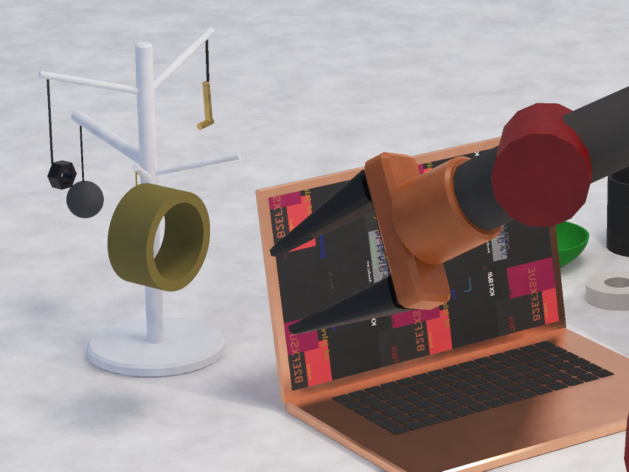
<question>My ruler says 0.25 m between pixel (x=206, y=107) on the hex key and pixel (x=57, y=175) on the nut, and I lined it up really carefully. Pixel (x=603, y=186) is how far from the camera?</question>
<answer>roughly 4.48 m</answer>
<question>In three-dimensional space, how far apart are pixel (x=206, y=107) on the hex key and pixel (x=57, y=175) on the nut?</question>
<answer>0.25 m</answer>
